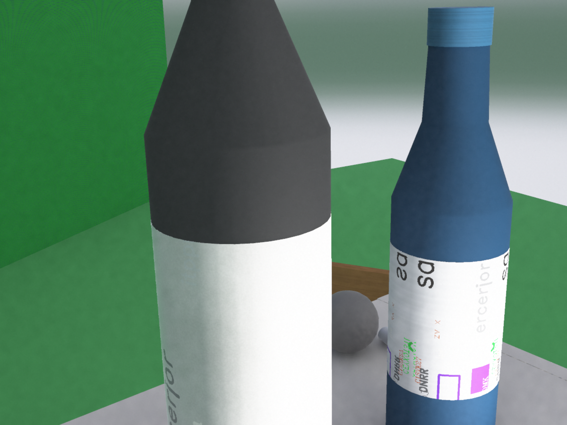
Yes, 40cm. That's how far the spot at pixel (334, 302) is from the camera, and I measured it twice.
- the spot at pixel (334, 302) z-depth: 40cm
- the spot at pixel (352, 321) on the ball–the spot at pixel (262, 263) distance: 18.1cm
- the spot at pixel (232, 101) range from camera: 21.3cm
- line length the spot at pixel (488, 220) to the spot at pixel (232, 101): 12.3cm
